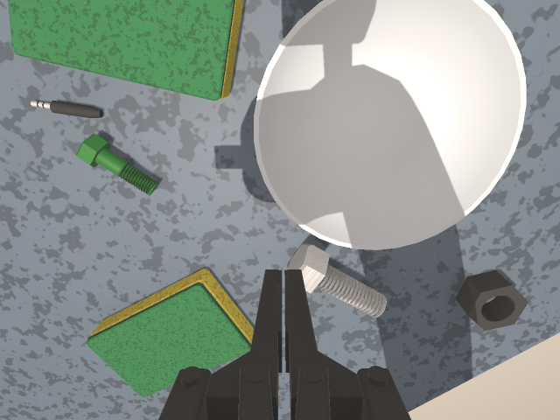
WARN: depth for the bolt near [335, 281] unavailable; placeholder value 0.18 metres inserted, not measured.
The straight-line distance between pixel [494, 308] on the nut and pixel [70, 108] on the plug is 0.344 metres.
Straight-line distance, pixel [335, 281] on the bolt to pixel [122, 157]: 0.175 metres.
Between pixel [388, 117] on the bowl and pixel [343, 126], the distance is 0.029 metres.
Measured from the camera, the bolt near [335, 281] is 0.232 metres away.
